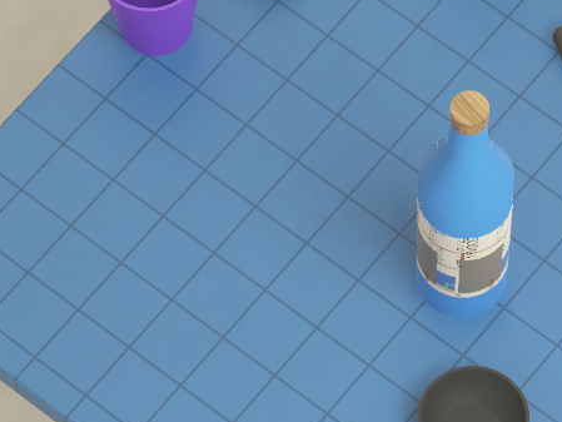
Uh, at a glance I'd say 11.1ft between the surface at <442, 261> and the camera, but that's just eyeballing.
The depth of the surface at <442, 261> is 9.7ft.
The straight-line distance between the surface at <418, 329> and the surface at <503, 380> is 0.3ft.
